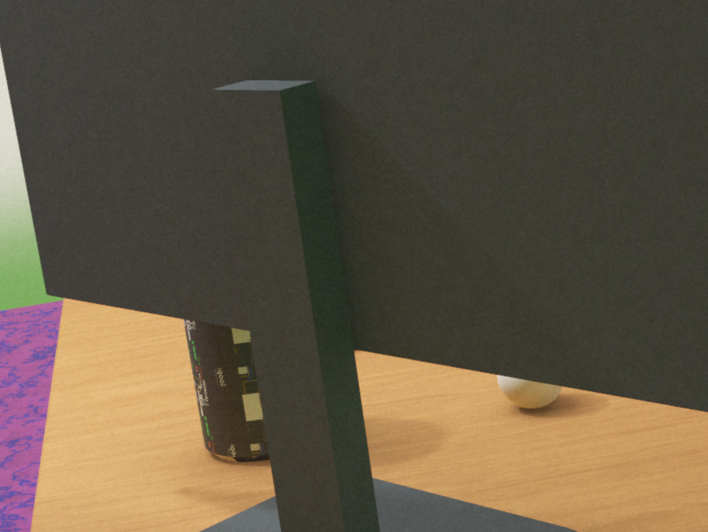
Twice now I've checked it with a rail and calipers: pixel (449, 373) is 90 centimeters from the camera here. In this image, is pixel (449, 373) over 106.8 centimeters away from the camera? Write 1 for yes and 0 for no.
0
